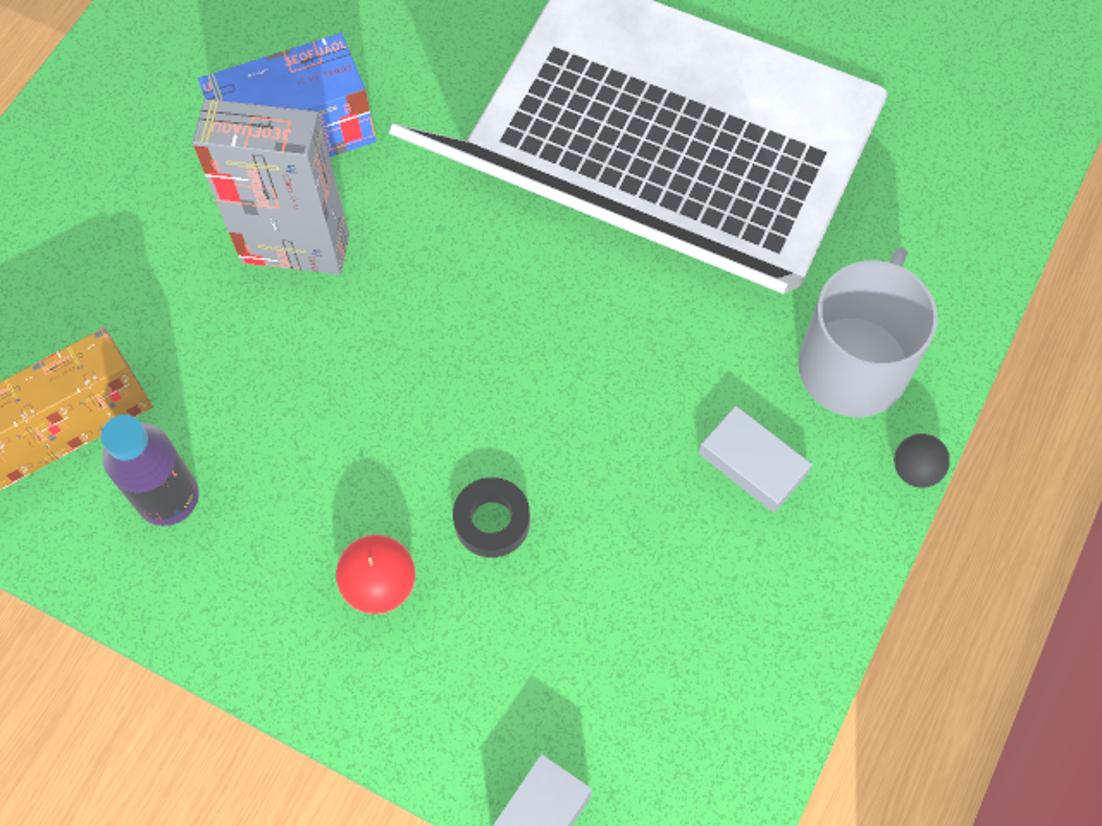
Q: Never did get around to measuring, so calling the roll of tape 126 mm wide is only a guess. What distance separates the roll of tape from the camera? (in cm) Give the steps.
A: True span: about 5.9 cm
Opposite edges: (453, 517), (529, 517)
Apparent span = 529 - 453 = 76 px
Focal length: about 1450 px
Distance from the camera = focal length * true span / apparent span = 1450 * 5.9 / 76 = 112.6 cm
